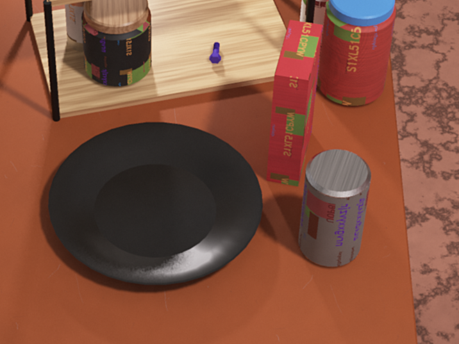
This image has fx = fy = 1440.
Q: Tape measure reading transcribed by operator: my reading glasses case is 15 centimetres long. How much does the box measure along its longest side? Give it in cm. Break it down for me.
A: Depth ≈ 159.0 cm
Opposite edges: (284, 183), (301, 21)
Size in the image = √((301 - 284)² + (183 - 21)²) = 163 px
True size = depth · size in the image / focal length = 159.0 · 163 / 1440 = 18.0 cm
